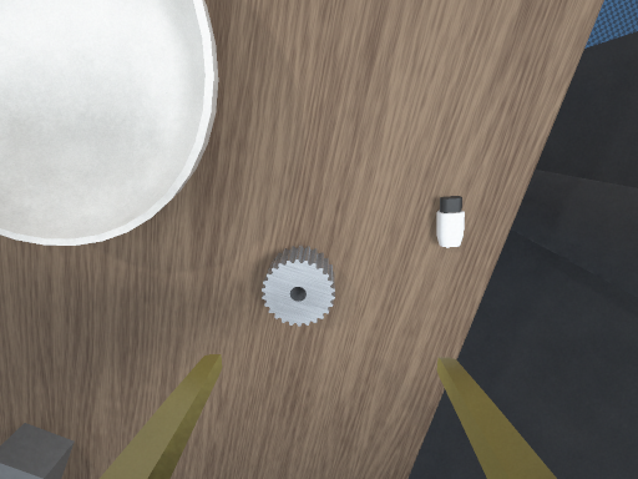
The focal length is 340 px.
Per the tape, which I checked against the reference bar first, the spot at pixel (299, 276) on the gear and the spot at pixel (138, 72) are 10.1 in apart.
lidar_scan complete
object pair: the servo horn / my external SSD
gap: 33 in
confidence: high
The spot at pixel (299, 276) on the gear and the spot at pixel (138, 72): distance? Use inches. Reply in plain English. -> I get 10.1 in.
